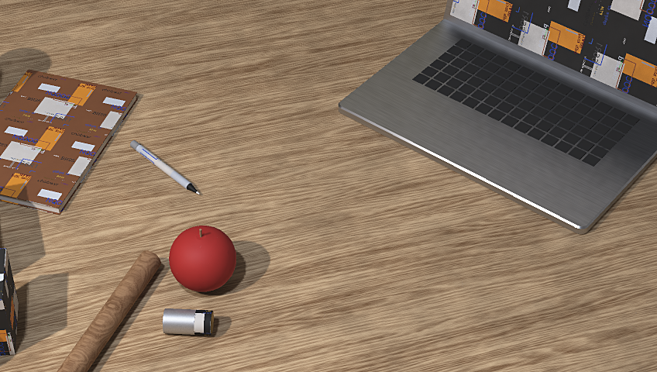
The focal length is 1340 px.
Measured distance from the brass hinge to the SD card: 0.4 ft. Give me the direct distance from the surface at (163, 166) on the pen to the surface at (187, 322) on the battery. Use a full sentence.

Measured point to point, the surface at (163, 166) on the pen and the surface at (187, 322) on the battery are 0.9 ft apart.

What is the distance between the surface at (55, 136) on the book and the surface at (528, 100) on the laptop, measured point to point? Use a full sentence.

Going straight from the surface at (55, 136) on the book to the surface at (528, 100) on the laptop covers 1.9 ft.

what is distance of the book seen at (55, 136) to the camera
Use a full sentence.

The scene depth at the book seen at (55, 136) is 5.3 ft.

